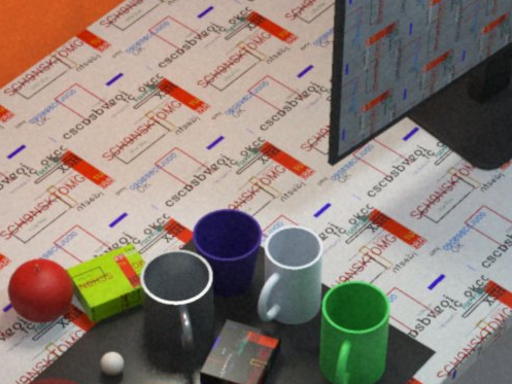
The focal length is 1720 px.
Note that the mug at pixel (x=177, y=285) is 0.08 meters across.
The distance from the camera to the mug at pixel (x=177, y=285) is 2.08 meters.
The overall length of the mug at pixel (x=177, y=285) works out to 0.11 meters.
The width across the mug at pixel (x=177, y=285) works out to 0.08 meters.
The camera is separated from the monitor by 2.12 meters.
